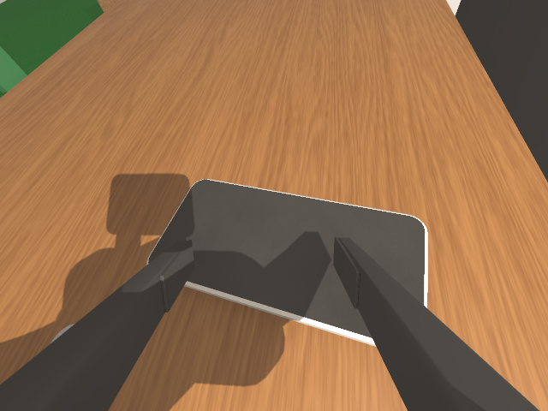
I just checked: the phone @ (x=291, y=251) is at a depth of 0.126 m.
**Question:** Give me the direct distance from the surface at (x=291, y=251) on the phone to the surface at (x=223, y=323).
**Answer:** about 0.045 m

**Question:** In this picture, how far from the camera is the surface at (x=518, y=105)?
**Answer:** about 0.428 m

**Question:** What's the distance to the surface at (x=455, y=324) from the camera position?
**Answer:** about 0.106 m

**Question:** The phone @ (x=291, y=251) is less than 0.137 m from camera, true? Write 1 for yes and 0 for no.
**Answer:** 1

